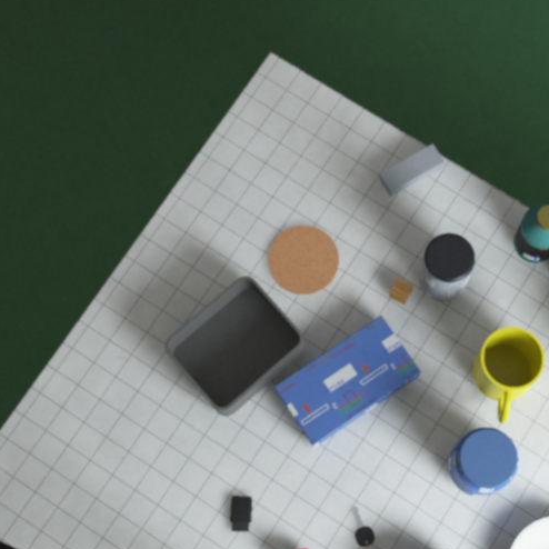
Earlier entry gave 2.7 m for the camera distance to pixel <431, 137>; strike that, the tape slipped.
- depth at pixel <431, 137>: 2.41 m
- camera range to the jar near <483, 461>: 1.51 m
